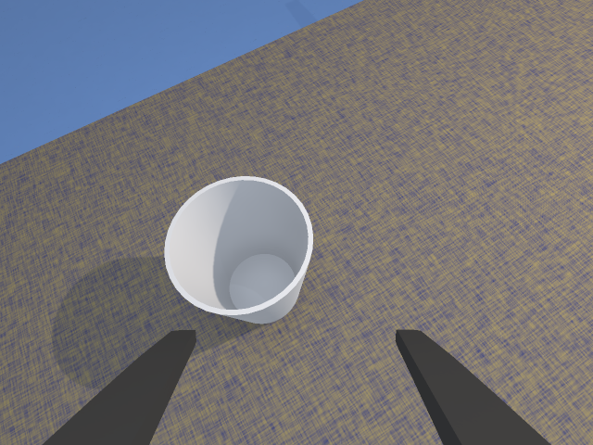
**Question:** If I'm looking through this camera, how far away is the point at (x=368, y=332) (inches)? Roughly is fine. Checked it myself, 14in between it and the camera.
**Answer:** 14

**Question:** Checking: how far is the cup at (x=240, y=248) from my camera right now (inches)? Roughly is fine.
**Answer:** 15

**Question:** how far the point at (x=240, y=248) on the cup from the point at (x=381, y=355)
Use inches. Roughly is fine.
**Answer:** 7

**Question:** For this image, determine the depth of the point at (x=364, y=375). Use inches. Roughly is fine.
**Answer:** 13

